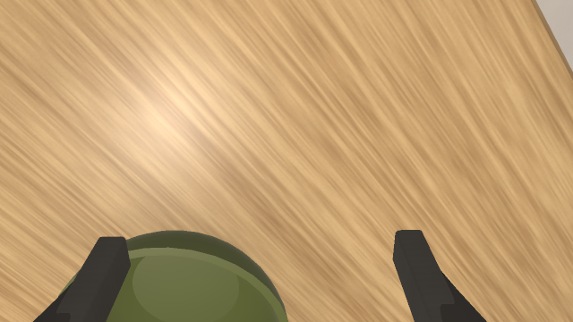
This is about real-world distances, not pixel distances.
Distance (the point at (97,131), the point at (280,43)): 7 centimeters
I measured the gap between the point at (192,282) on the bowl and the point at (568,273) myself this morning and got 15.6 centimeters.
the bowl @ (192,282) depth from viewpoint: 18.7 centimeters
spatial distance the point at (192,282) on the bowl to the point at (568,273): 15.6 centimeters
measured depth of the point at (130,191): 17.2 centimeters
